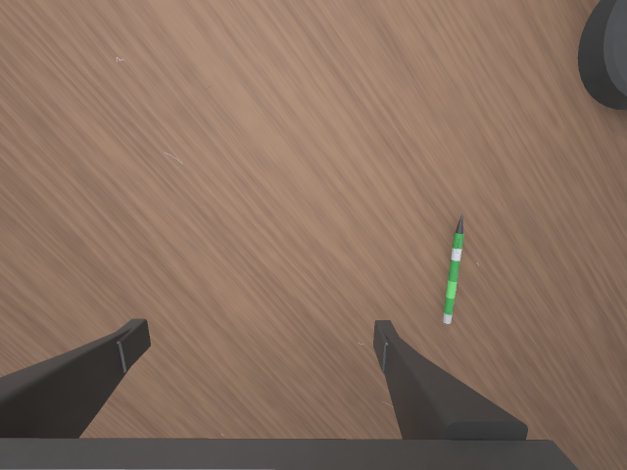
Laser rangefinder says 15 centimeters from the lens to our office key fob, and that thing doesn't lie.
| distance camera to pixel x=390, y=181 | 21 centimeters |
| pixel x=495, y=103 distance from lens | 19 centimeters |
